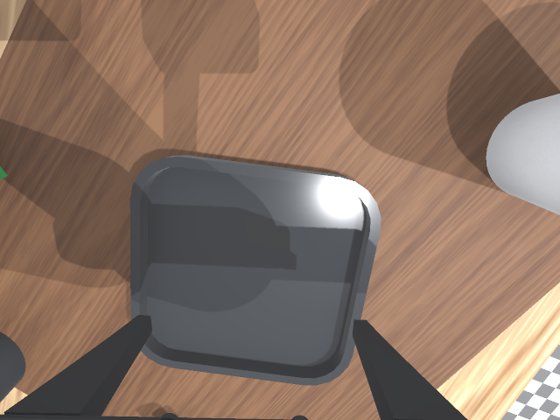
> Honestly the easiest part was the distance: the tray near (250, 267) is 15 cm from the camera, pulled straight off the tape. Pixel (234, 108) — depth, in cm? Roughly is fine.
13 cm
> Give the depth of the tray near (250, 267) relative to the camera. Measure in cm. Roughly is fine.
15 cm
